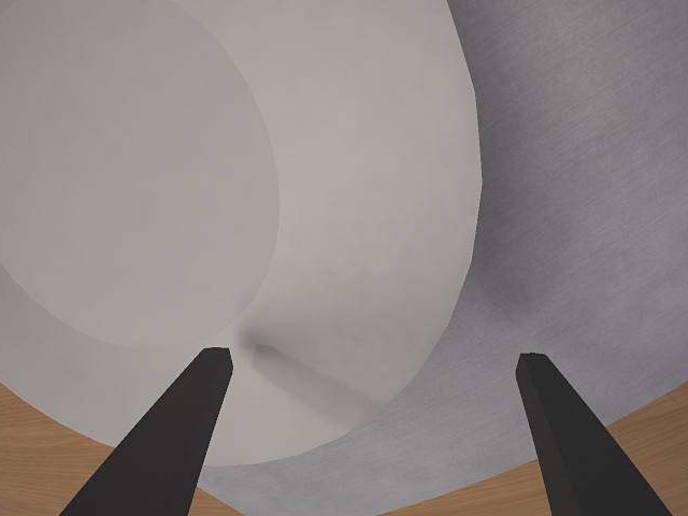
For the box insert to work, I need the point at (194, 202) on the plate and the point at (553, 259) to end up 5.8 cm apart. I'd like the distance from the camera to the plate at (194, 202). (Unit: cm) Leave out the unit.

9.8

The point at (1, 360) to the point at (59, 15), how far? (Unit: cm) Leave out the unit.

11.8

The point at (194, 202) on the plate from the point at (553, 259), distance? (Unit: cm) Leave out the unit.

8.6

